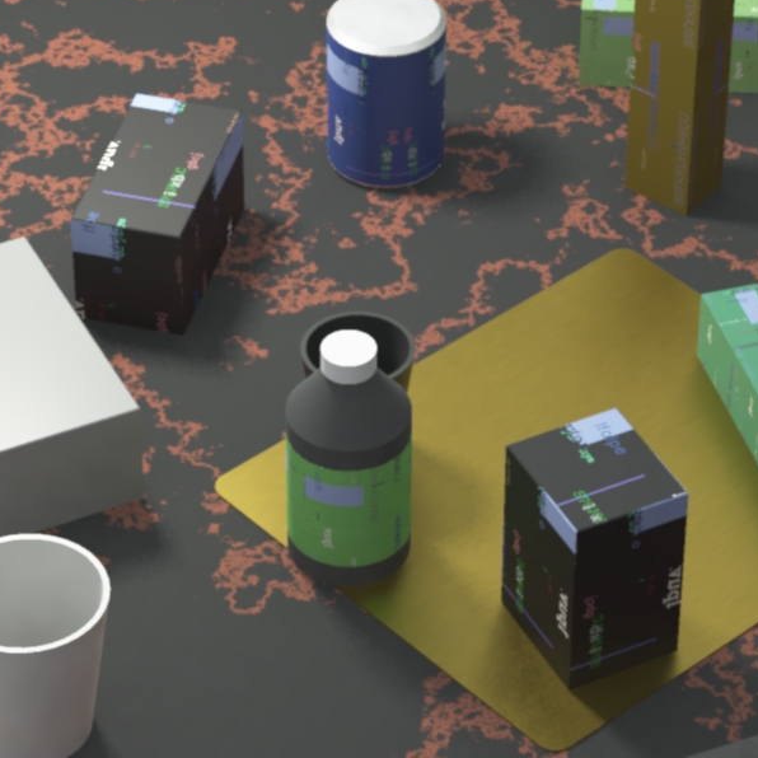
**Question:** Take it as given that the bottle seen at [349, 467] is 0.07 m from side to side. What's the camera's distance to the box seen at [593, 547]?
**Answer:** 2.12 m

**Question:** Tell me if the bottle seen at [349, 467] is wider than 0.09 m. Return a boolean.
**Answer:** false

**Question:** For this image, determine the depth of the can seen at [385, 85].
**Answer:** 2.49 m

